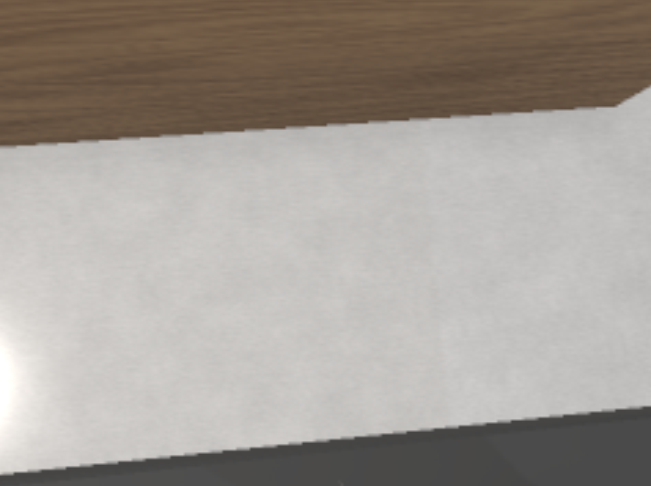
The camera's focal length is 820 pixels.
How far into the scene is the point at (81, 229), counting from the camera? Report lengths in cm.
100.8
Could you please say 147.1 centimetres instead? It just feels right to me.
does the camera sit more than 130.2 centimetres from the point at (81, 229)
nope
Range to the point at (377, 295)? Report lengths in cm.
107.2
